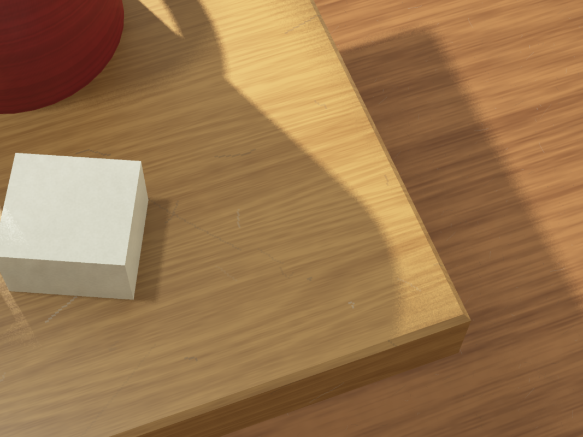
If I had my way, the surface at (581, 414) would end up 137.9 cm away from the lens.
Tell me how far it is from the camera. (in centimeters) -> 99.3 cm
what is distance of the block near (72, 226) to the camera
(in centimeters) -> 32.2 cm
